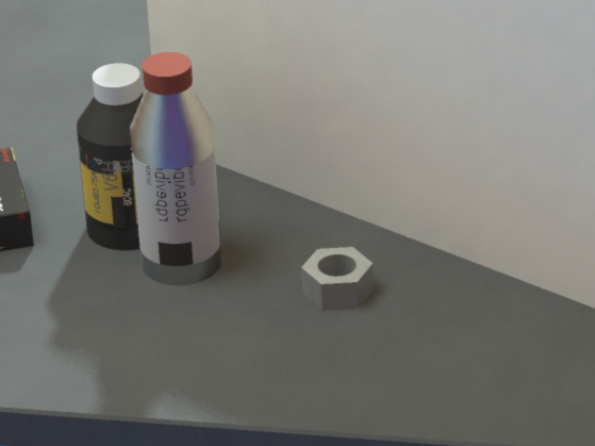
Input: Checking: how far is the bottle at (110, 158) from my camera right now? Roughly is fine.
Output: approximately 1.6 m
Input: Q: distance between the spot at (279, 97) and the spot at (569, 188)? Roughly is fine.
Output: approximately 0.2 m
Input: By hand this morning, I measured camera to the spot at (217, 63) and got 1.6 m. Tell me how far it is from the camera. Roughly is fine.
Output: 1.6 m
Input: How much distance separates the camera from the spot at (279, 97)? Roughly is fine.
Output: approximately 1.6 m
